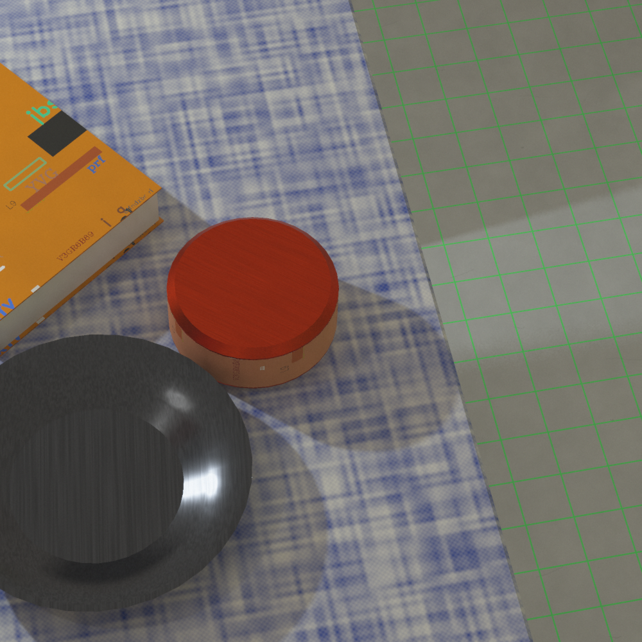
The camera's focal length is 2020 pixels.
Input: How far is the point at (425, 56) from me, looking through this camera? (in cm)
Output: 228.3 centimetres
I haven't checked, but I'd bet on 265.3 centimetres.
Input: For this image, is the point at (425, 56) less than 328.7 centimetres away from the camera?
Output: yes
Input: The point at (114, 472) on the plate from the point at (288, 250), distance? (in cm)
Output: 14.1 centimetres
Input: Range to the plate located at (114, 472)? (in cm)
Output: 96.9 centimetres
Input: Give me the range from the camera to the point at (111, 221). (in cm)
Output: 102 centimetres
